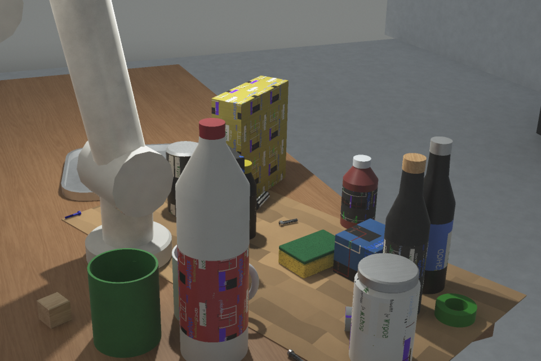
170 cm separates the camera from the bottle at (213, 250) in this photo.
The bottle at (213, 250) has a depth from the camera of 170 cm.
